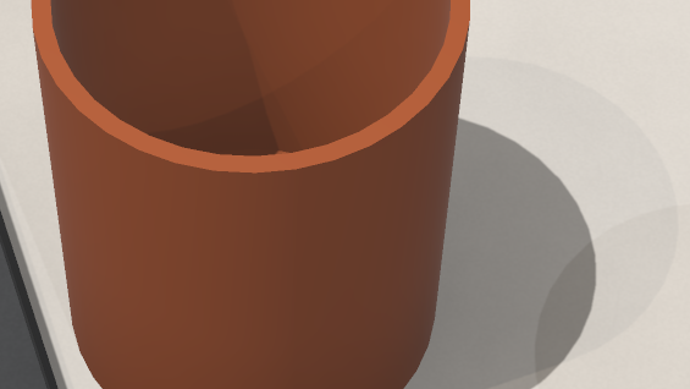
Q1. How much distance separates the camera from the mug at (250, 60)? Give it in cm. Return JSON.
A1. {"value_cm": 39.4}

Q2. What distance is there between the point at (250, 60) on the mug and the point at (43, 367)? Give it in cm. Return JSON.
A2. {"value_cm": 6.7}

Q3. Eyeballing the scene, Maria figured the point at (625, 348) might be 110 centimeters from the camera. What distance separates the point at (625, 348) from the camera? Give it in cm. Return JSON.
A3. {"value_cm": 39.7}

